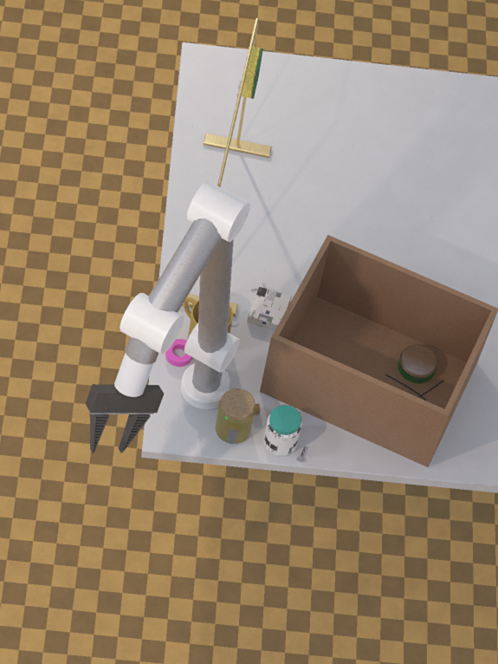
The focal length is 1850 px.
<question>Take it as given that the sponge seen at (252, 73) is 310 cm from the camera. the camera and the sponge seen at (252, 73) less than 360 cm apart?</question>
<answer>Yes</answer>
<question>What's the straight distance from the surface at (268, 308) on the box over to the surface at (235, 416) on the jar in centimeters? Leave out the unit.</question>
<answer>28</answer>
